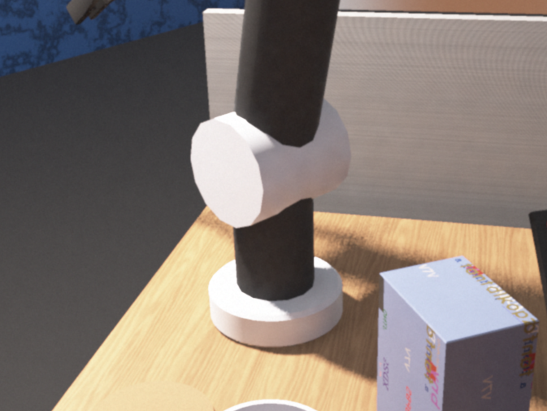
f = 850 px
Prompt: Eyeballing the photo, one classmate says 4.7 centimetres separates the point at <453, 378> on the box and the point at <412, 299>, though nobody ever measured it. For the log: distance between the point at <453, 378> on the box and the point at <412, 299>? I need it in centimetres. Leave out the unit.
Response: 5.8

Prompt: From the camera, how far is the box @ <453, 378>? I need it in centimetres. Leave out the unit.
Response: 51.7

